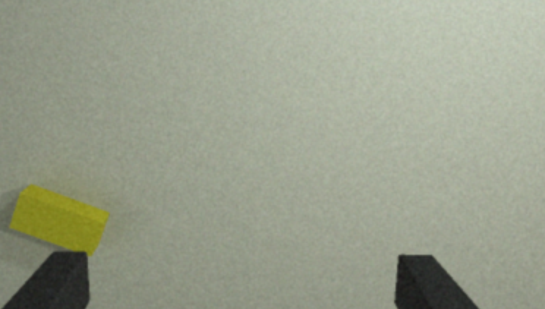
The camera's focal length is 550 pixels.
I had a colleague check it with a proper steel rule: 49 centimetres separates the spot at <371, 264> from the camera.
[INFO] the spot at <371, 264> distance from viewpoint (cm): 49
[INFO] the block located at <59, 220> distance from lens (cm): 44
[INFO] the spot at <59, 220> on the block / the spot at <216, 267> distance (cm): 14
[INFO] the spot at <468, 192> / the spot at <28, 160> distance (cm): 37
